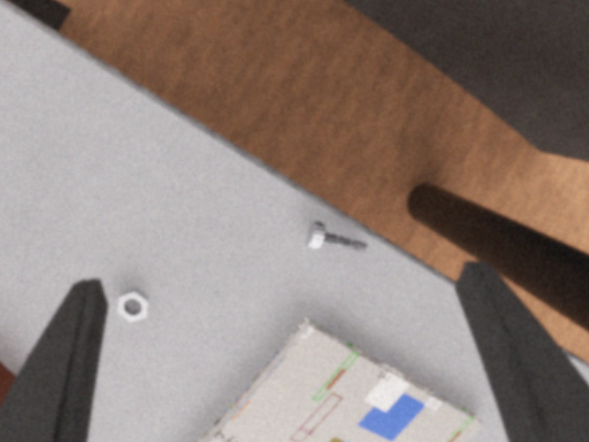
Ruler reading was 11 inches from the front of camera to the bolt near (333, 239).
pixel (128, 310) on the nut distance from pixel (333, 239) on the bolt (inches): 5
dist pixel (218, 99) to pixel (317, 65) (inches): 8
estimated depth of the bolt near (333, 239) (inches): 11
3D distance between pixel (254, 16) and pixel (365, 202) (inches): 18
